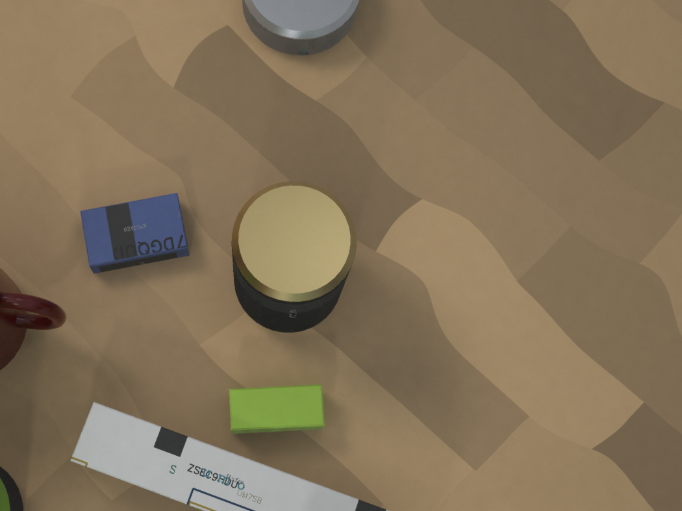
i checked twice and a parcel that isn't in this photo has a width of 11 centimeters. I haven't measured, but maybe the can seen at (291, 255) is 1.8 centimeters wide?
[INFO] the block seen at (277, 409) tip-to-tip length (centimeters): 6
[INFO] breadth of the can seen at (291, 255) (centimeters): 7.1
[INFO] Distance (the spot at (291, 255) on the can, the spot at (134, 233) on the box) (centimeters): 14
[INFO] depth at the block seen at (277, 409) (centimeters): 66.9
